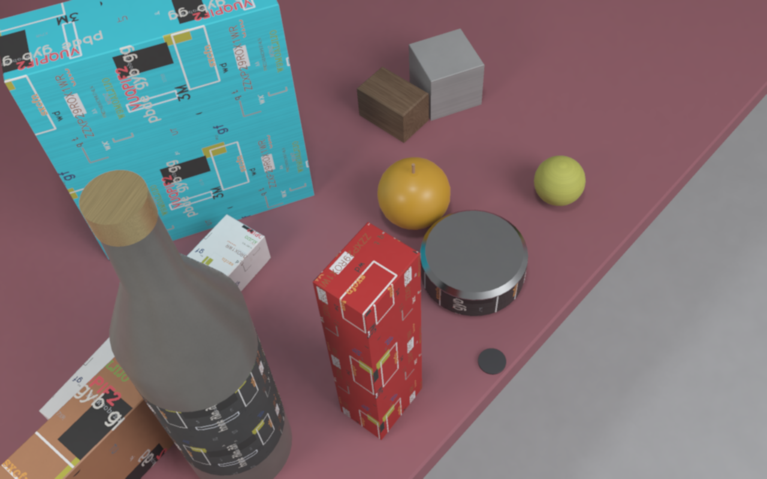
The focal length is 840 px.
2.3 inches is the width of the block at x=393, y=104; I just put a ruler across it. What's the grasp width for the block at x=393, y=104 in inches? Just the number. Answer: 2.3
